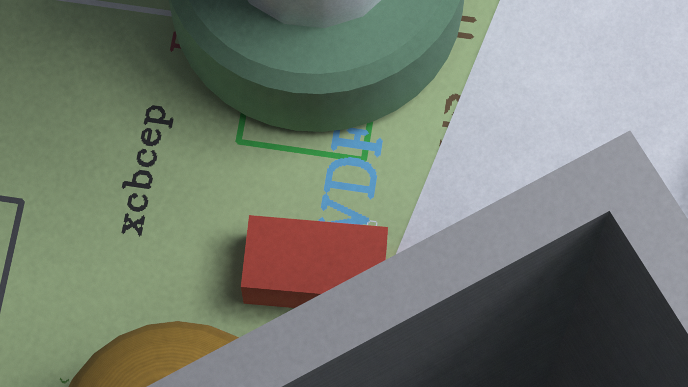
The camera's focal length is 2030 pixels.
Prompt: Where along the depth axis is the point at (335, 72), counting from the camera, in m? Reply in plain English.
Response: 0.53 meters or so.

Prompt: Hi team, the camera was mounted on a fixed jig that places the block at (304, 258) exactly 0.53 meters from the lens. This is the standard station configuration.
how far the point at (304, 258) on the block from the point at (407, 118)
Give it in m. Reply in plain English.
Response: It comes to 0.06 meters.

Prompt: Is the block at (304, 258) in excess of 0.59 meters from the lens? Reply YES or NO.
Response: NO.

